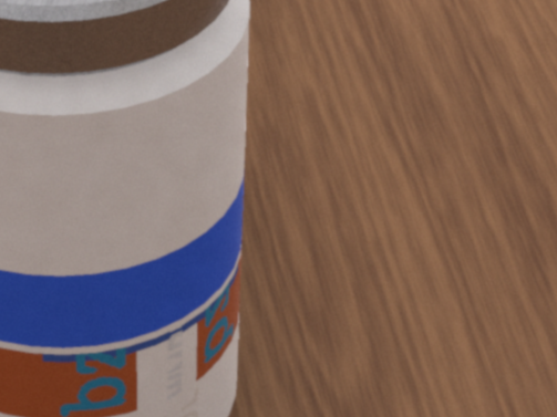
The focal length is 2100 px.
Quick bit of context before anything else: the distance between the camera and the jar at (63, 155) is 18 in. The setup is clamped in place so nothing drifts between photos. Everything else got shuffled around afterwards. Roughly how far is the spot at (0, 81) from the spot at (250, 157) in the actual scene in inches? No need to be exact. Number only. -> 8
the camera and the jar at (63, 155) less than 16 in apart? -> nope
